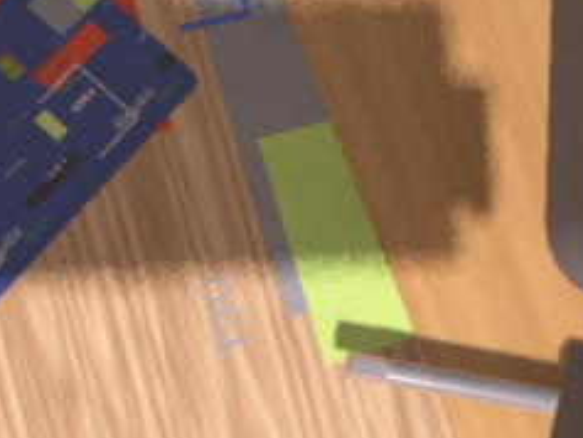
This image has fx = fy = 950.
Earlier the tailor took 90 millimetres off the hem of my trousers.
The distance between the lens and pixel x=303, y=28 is 269 millimetres.
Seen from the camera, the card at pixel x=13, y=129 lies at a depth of 245 millimetres.
